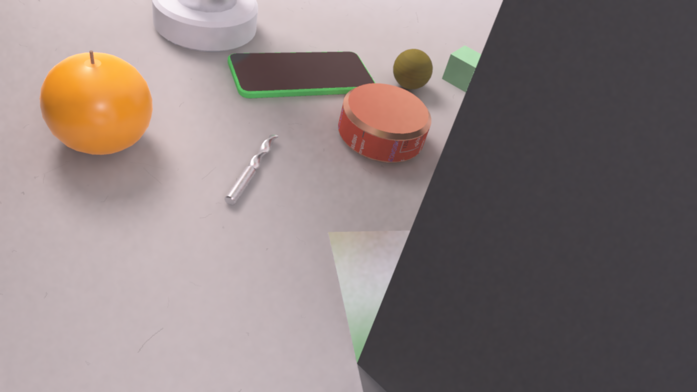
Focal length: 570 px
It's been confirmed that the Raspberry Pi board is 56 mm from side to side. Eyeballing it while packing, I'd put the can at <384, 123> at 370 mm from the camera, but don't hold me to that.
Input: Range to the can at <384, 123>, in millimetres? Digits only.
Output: 515
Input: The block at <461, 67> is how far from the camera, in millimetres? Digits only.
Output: 635
